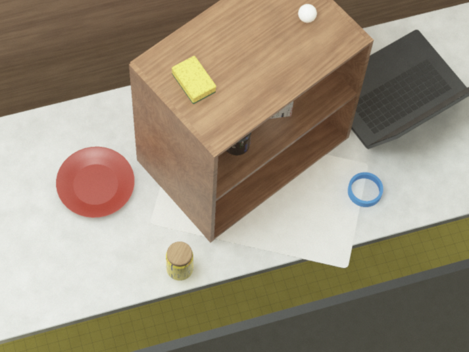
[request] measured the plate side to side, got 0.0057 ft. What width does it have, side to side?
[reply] 0.0057 ft can't be right. It looks like about 0.7 ft.
